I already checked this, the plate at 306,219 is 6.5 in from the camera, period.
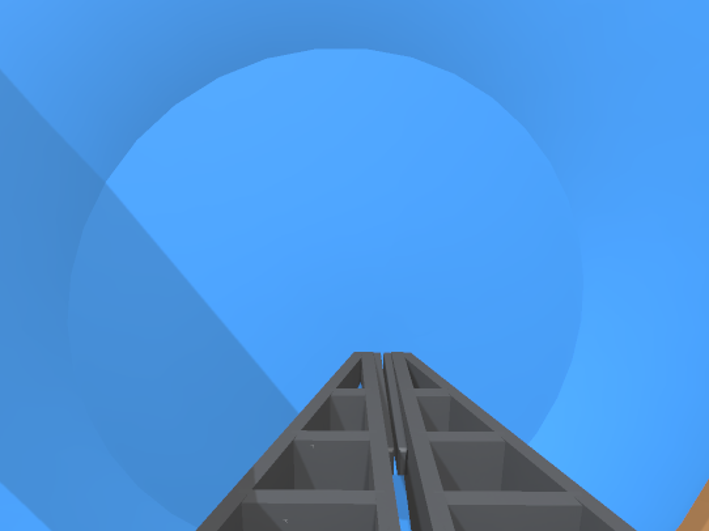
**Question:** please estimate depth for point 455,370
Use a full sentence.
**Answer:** Point 455,370 has a depth from the camera of 7.3 in.

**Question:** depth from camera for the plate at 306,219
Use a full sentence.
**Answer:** The plate at 306,219 sits 6.5 in from the camera.

